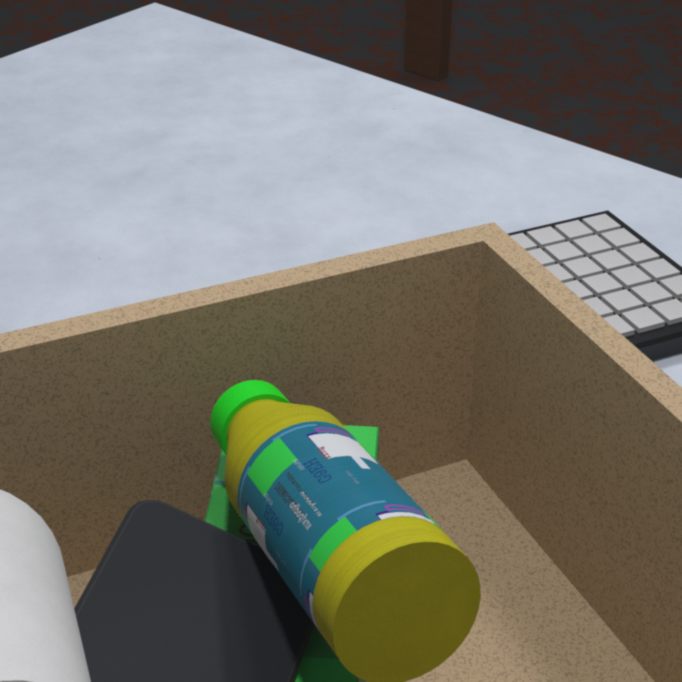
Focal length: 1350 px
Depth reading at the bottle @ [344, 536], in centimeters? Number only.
38.6
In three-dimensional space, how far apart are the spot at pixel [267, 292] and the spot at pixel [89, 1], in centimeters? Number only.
349.4
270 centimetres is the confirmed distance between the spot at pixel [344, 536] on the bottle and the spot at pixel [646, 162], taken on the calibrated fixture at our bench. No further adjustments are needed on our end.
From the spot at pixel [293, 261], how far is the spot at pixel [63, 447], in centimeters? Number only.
27.8
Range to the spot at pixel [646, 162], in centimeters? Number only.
295.8
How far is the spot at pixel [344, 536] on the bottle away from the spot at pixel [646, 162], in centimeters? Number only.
270
